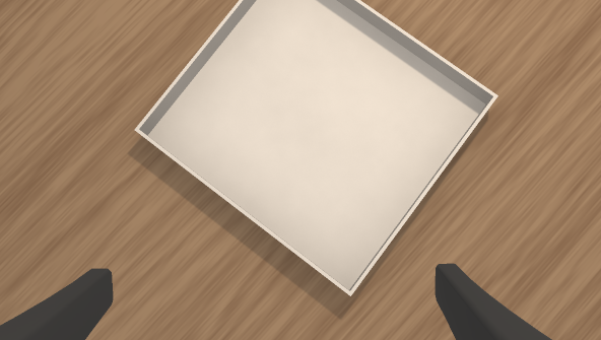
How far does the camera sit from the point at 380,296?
Estimated at 45.9 centimetres.

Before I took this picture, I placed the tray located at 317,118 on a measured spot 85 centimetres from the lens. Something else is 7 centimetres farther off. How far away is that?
That comes to 92 centimetres.

